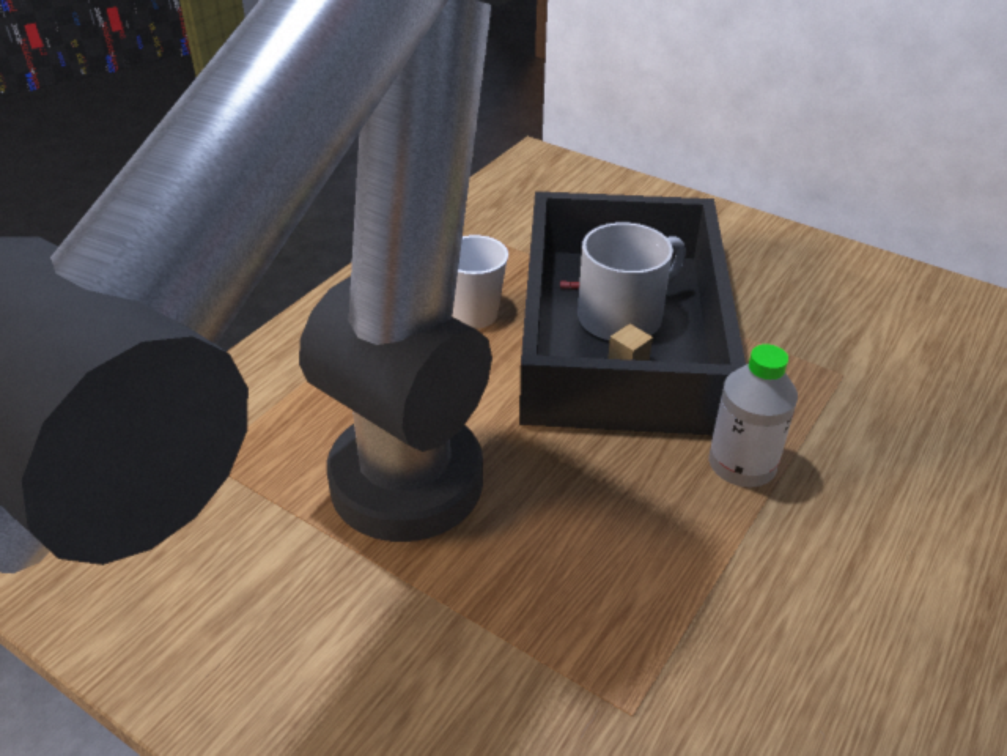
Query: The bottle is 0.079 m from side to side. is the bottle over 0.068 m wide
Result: Yes.
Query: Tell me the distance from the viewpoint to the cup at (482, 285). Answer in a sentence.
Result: It's 1.279 m away.
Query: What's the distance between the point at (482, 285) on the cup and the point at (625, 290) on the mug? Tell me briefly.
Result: 0.193 m
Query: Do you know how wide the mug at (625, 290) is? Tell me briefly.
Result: 0.113 m wide.
